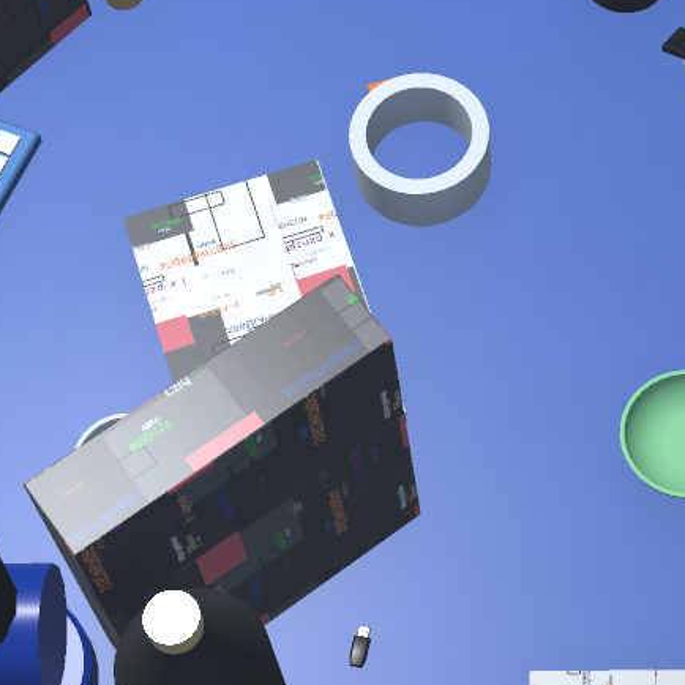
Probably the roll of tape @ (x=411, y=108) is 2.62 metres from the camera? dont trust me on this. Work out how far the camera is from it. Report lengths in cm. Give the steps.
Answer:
Physical size ~ 9.8 cm
Edges: (351, 149), (490, 149)
Size in the image = 490 - 351 = 139 px
Focal length ~ 2380 px
Distance = focal length * physical size / size in the image = 2380 * 9.8 / 139 = 167.8 cm
